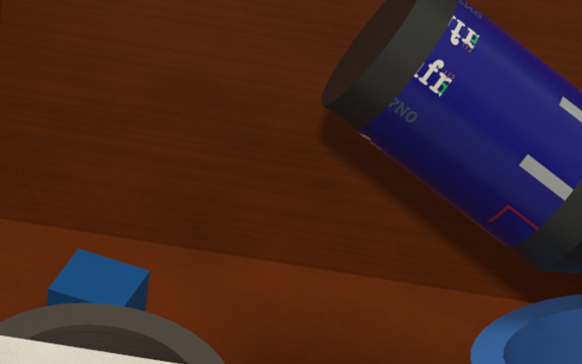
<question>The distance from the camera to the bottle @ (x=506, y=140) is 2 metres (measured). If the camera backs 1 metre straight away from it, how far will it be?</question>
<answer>That comes to 3 metres.</answer>
